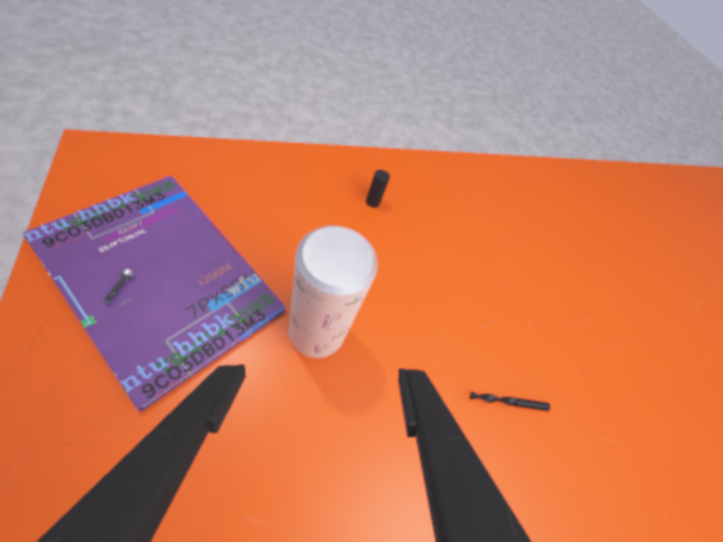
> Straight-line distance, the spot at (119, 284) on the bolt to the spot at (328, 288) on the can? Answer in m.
0.209 metres
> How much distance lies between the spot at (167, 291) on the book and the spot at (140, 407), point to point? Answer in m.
0.098 metres
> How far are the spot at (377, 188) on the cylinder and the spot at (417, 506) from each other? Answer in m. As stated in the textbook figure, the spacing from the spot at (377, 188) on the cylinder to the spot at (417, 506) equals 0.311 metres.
0.311 metres
